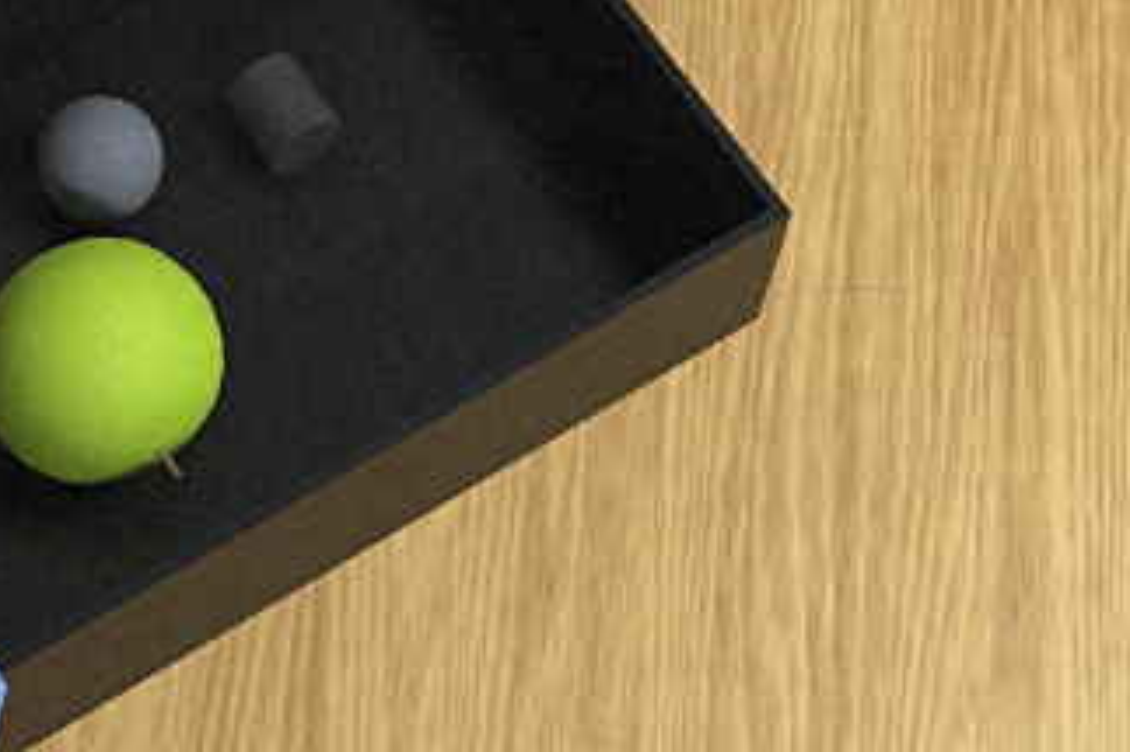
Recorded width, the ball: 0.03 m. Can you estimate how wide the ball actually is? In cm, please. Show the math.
Real size = 3.0 cm (from the question)
Answer: 3.0 cm
